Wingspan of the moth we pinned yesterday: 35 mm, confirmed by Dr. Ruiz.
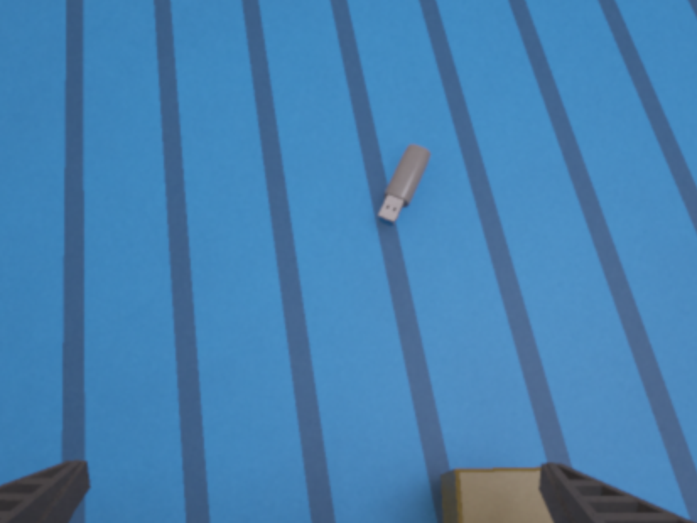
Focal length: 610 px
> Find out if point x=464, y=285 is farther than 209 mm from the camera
Yes
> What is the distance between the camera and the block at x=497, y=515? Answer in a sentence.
I'd estimate 193 mm.
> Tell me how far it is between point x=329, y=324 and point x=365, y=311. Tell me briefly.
Roughly 17 mm.
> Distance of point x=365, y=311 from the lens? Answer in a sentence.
Point x=365, y=311 sits about 274 mm away.
